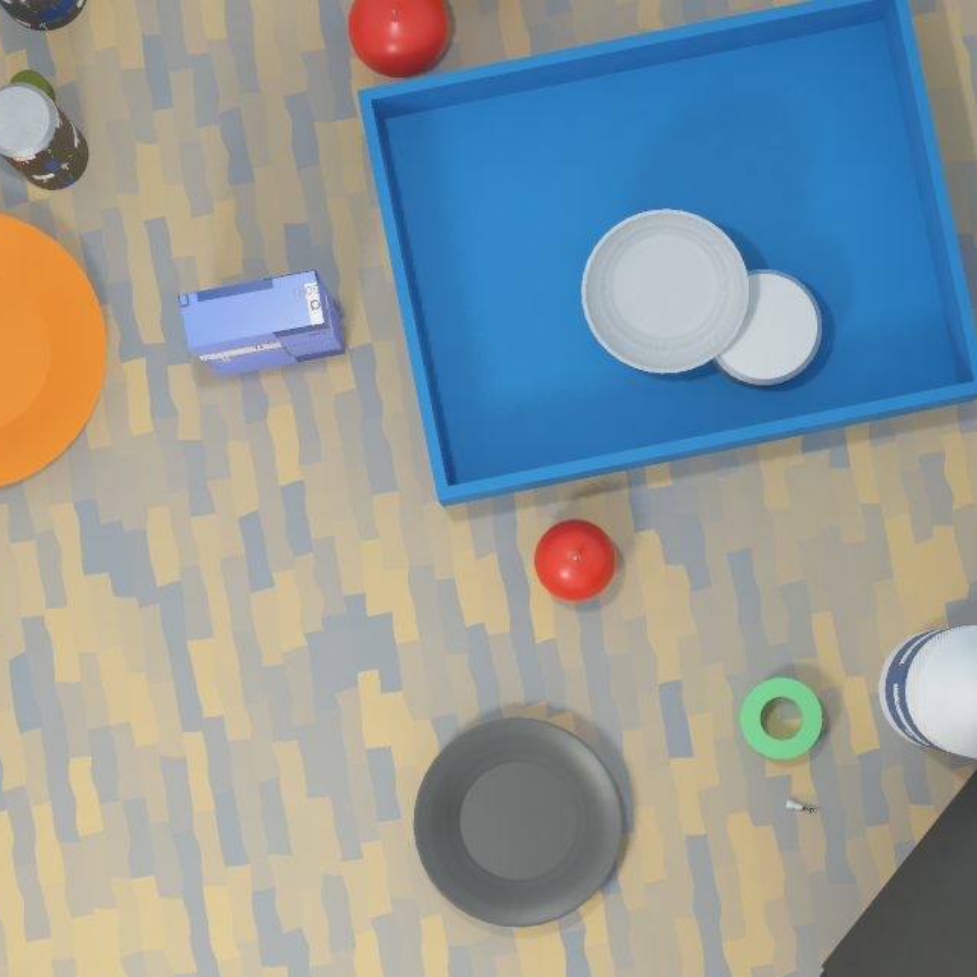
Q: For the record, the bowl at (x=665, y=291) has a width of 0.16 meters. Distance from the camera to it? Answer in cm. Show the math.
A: Physical size = 16.0 cm, as given
Endpoints: (582, 291), (747, 291)
Size in pixels = 747 − 582 = 165 px
Focal length ≈ 2670 px
Depth = focal length × physical size / size in pixels = 2670 × 16.0 / 165 = 258.9 cm
